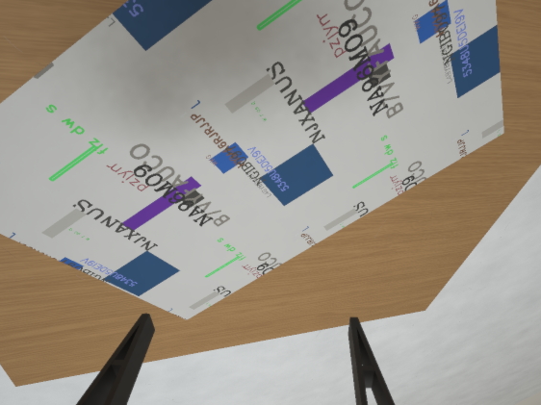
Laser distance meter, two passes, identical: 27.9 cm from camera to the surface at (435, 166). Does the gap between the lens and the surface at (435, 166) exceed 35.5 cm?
no
